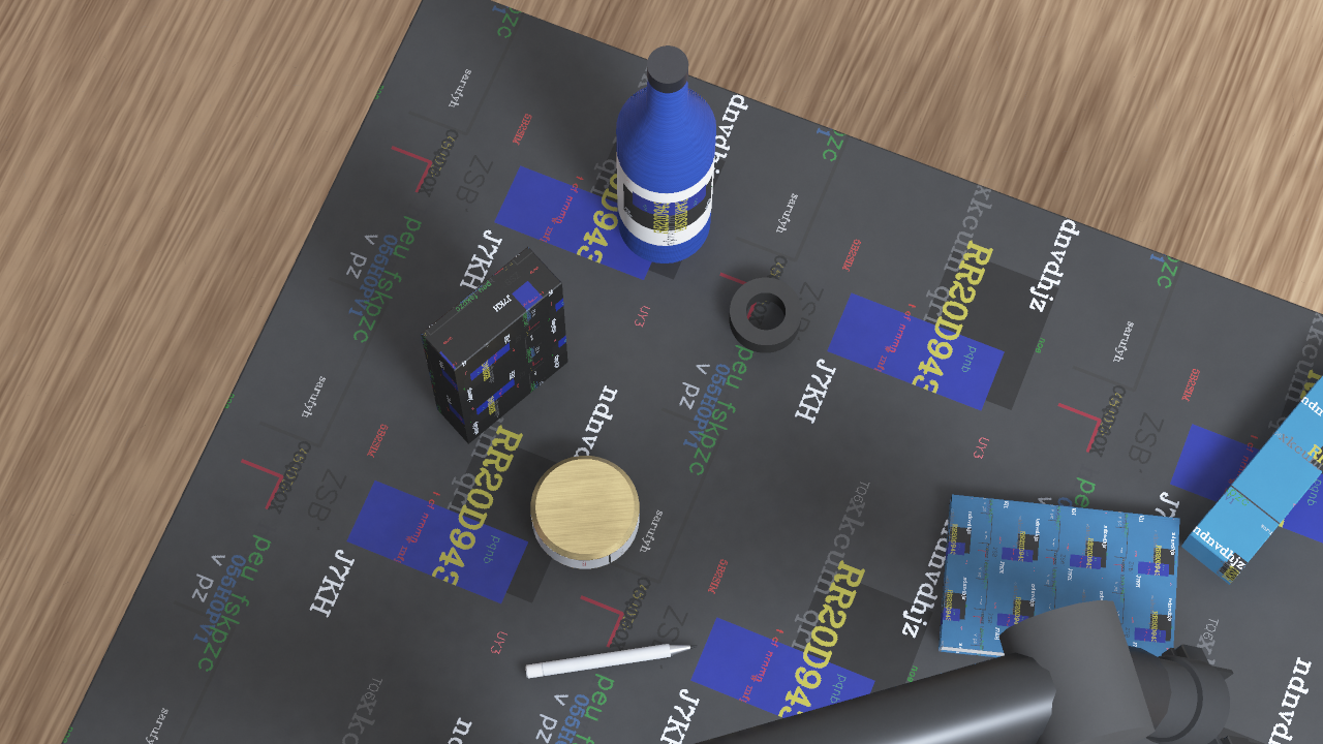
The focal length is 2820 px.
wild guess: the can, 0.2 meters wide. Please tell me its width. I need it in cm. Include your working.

Distance ≈ 219.2 cm
Edge pixels: (530, 512), (639, 512)
Size in pixels = 639 − 530 = 109 px
Real size = distance × size in pixels ÷ focal length = 219.2 × 109 ÷ 2820 = 8.5 cm
